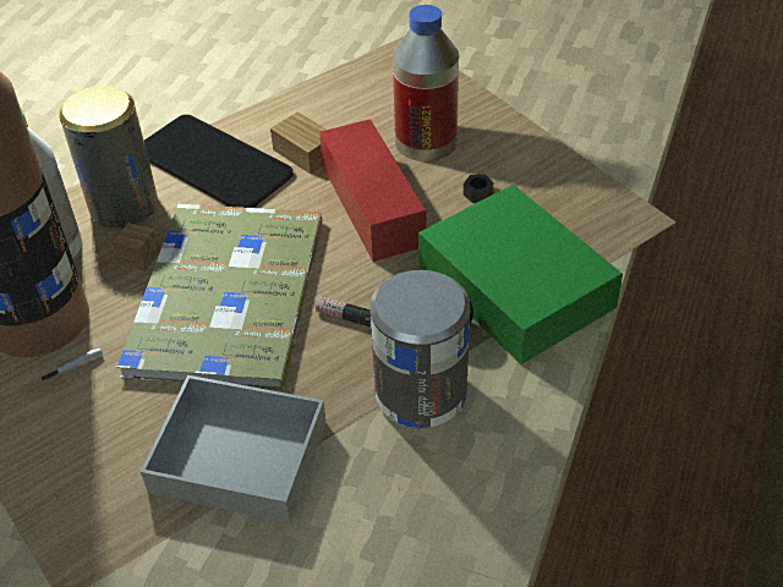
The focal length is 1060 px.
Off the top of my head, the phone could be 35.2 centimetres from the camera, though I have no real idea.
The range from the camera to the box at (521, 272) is 89.1 centimetres.
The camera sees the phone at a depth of 105.8 centimetres.
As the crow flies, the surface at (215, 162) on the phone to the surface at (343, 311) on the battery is 24.8 centimetres.
